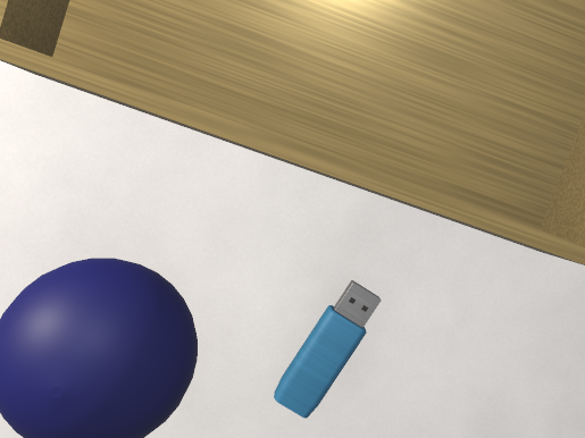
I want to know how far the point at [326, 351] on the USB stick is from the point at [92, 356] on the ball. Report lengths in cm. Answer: Roughly 7.7 cm in a straight line.
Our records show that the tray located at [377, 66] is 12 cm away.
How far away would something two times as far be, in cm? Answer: It works out to 24 cm.
